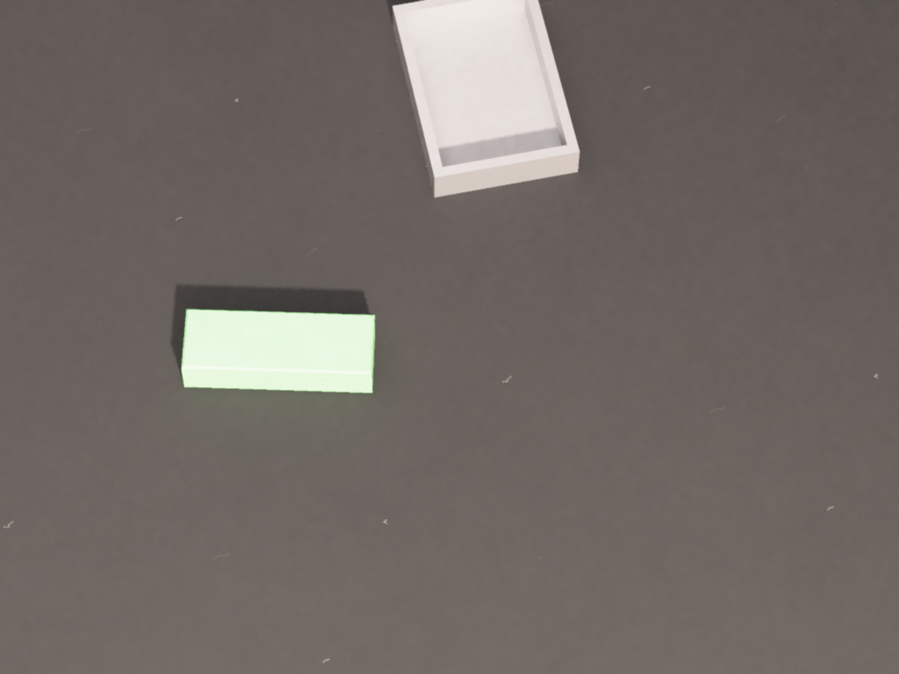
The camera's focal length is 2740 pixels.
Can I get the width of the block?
3.3 cm
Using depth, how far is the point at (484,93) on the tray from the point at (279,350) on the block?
16.7 cm
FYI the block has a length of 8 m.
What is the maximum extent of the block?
About 8 cm, going by the photo. Is 8 m a typo?
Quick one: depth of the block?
116.2 cm
